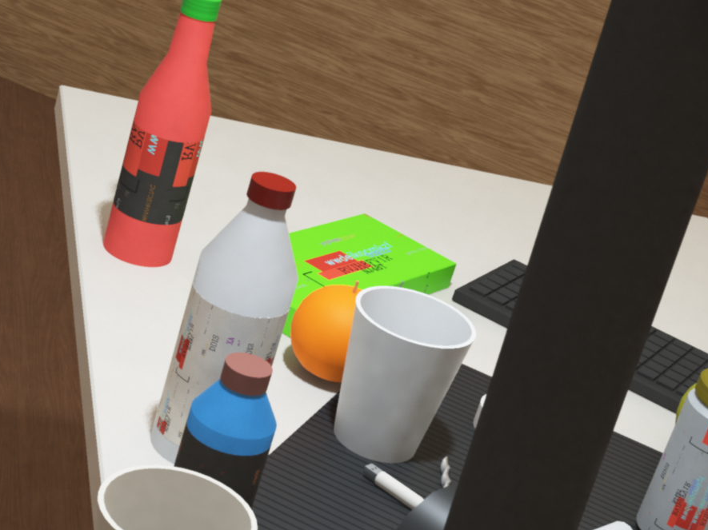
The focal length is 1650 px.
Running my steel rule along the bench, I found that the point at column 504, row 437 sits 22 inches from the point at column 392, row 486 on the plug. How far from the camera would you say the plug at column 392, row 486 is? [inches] 49.9 inches.
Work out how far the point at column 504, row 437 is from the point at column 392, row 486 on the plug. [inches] 22 inches
